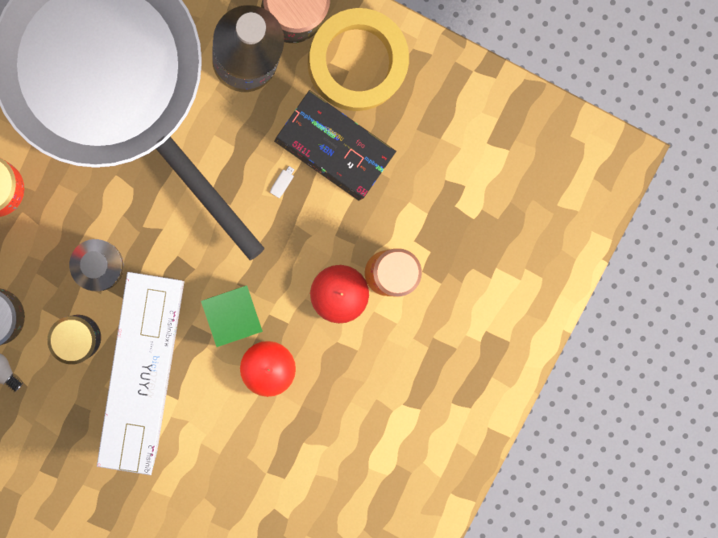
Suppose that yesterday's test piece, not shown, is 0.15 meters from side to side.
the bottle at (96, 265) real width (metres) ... 0.06
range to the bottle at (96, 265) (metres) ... 2.31
